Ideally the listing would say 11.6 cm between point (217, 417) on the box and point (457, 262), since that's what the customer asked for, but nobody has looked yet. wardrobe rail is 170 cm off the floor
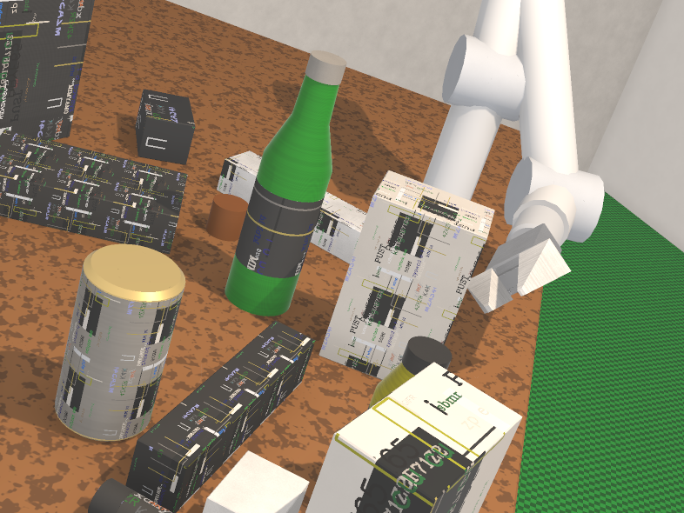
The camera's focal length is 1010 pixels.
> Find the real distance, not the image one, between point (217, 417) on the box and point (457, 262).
23.1 cm
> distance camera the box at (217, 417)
67.7 cm
